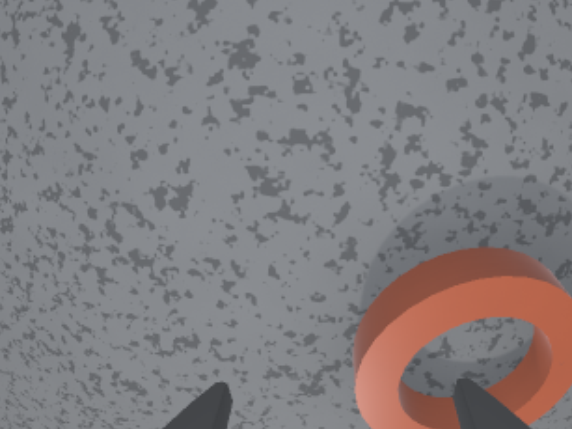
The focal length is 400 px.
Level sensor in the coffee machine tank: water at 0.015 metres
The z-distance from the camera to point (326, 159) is 0.149 metres.
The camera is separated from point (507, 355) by 0.176 metres.
